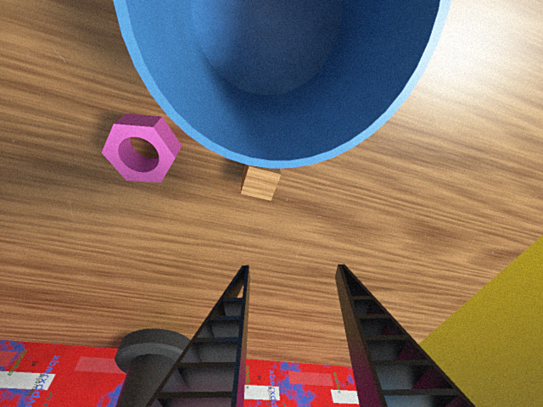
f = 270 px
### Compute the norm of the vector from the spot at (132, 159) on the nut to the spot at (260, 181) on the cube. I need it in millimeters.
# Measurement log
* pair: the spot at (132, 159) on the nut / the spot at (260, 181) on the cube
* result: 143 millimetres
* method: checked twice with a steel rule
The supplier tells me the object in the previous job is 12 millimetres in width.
143 millimetres.

